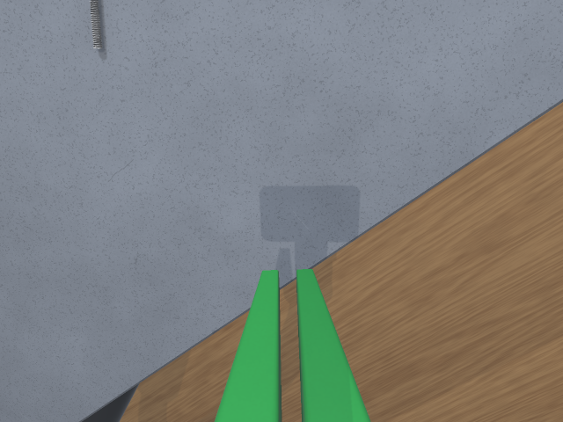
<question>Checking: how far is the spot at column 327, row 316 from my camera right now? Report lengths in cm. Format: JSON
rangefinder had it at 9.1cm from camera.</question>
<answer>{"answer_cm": 9.1}</answer>
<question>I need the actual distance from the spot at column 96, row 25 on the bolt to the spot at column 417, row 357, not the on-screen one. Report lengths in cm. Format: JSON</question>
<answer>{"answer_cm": 93.5}</answer>
